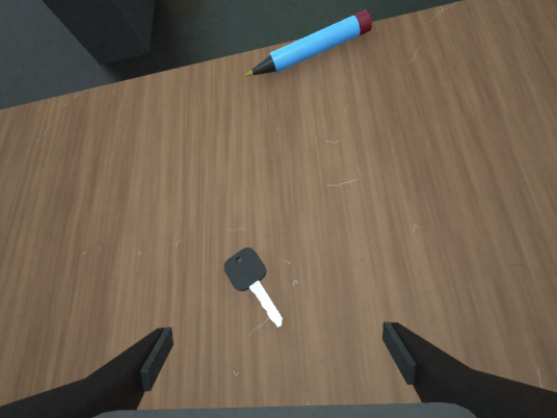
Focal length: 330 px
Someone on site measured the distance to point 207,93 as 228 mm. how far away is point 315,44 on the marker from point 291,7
1116 mm.
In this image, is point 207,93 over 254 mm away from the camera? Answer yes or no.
No.
